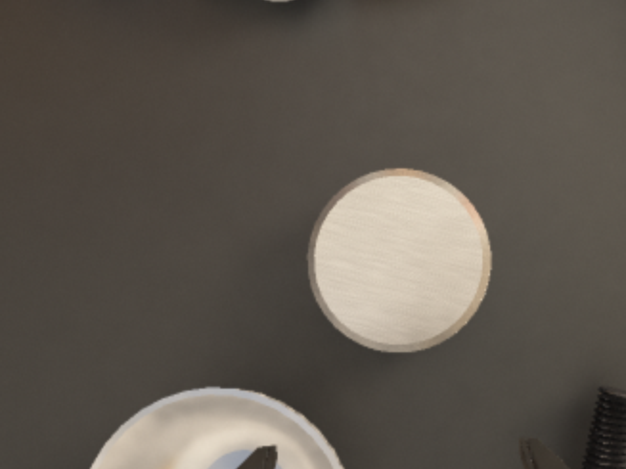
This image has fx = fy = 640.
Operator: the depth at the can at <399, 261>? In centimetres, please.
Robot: approx. 29.1 cm
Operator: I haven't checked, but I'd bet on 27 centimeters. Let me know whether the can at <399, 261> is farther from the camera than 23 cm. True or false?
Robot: true
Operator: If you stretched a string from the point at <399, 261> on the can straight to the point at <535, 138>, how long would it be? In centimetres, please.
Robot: approx. 9.8 cm
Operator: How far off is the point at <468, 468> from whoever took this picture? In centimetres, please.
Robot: approx. 31.2 cm
